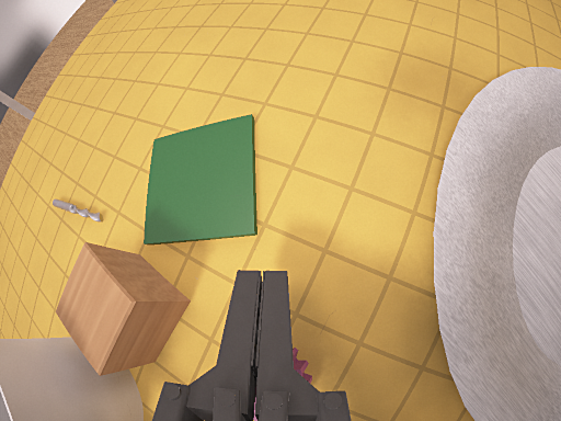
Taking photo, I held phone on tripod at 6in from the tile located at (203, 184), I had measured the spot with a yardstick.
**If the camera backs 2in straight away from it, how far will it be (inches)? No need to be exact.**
8

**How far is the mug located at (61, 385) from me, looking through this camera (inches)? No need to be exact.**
4

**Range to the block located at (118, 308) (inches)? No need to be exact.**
4

